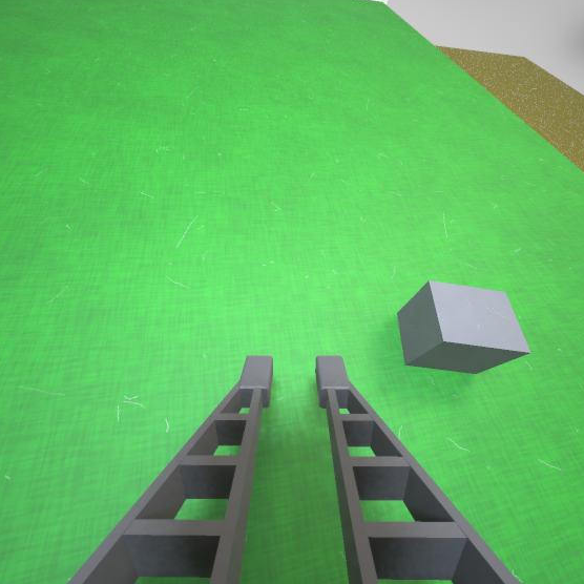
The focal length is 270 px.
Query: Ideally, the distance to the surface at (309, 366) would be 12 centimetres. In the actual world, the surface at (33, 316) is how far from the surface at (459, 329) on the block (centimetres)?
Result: 21.3 centimetres
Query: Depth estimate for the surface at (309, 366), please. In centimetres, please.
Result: 14.4 centimetres
